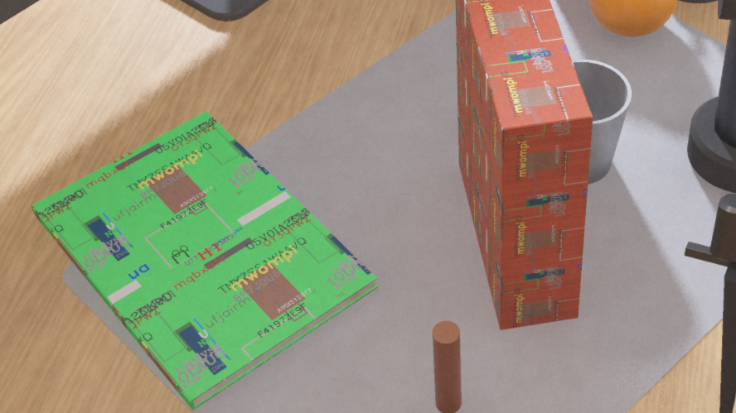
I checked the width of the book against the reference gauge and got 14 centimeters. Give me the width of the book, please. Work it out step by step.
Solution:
Actual size ≈ 14.0 cm (as stated)
There's nothing to calculate: the width is 14.0 cm.
